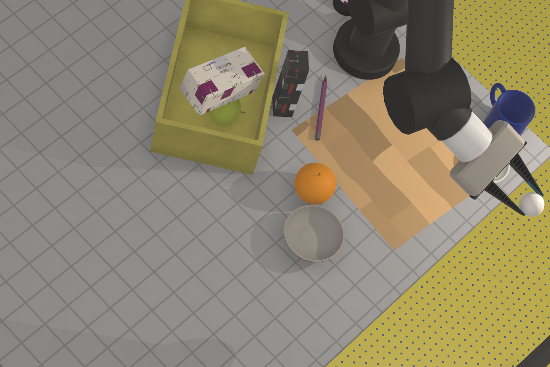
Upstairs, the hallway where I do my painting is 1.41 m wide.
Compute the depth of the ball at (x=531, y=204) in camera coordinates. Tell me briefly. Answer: The ball at (x=531, y=204) has a depth from the camera of 2.24 m.
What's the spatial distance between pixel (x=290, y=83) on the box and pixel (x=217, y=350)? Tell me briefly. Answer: Between pixel (x=290, y=83) on the box and pixel (x=217, y=350), the distance is 0.51 m.
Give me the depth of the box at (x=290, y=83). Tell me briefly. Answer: The camera sees the box at (x=290, y=83) at a depth of 2.45 m.
